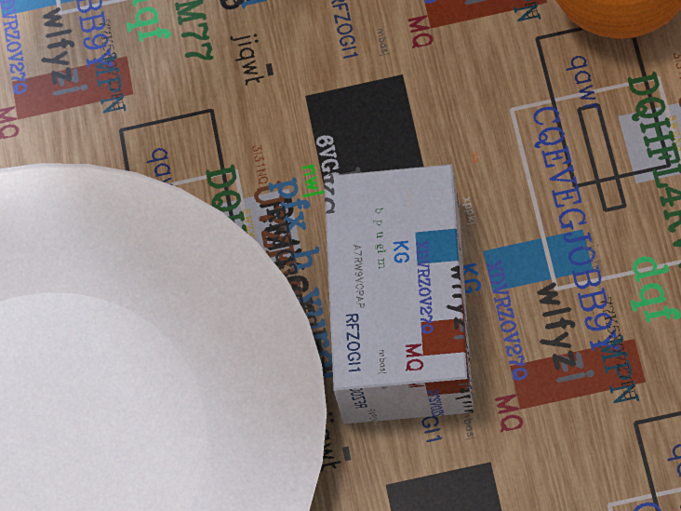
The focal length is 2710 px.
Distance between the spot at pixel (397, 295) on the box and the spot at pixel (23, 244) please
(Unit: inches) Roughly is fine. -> 7 in
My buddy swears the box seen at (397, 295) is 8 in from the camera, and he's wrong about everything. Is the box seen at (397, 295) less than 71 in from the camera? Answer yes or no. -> yes
